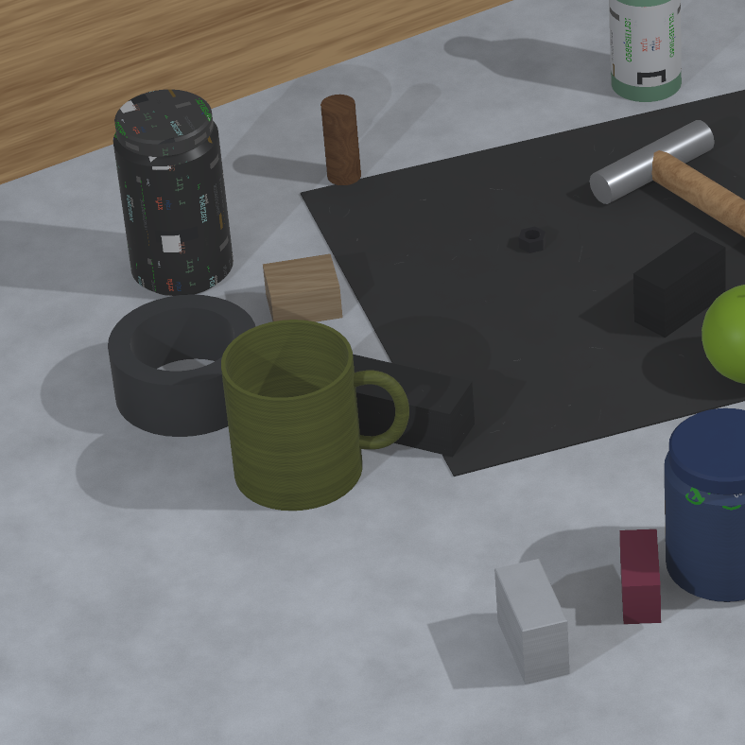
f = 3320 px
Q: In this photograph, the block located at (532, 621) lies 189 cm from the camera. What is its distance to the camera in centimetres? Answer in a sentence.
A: Along the camera's viewing axis, the block located at (532, 621) is 189 cm out.
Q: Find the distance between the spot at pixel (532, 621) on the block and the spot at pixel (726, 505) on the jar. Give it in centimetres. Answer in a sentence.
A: The 3D distance between the spot at pixel (532, 621) on the block and the spot at pixel (726, 505) on the jar comes to 13 cm.
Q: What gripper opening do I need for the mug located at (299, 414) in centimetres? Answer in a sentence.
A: For the mug located at (299, 414), the width is 11 cm.
